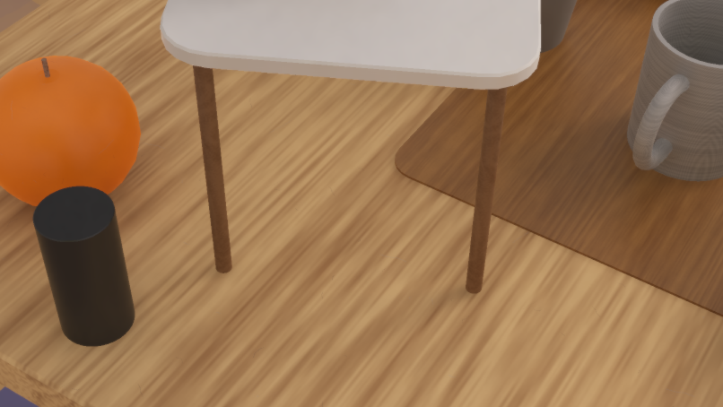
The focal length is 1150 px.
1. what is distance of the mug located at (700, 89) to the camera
Maybe 58.6 centimeters.
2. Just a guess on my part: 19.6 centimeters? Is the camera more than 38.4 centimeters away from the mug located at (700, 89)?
yes
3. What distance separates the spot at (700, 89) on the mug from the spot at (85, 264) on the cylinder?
31.7 centimeters or so.
